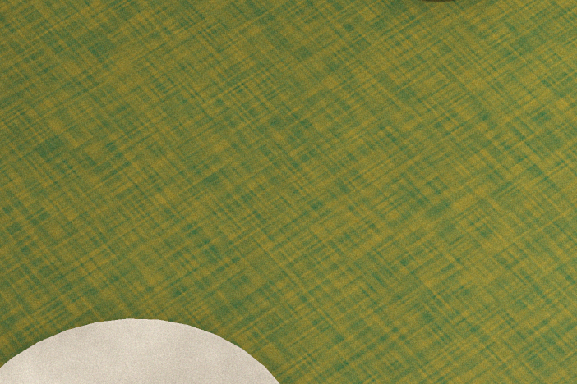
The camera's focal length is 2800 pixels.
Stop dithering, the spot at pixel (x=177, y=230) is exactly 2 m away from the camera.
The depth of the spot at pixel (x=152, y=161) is 2 m.
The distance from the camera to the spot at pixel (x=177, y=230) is 2 m.
